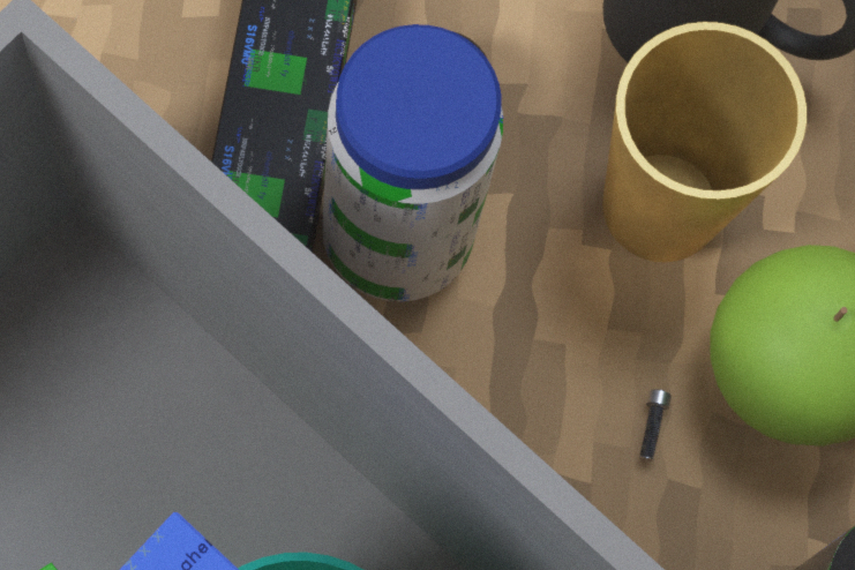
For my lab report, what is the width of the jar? About 5.9 centimeters across.
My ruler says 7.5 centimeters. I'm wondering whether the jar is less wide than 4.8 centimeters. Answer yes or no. no
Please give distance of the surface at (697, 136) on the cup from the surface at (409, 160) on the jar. Straight line: 22.3 centimeters.
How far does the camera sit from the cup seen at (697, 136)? 102.7 centimeters.
